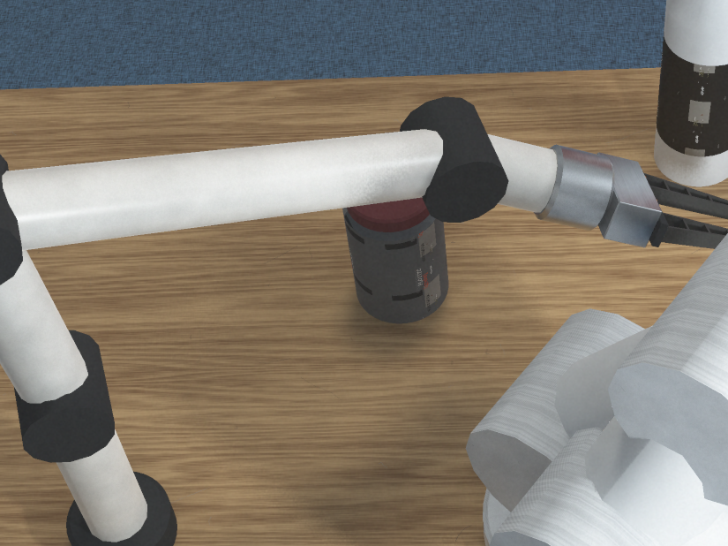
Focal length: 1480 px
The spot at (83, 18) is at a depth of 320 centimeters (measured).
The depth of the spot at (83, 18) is 320 centimeters.
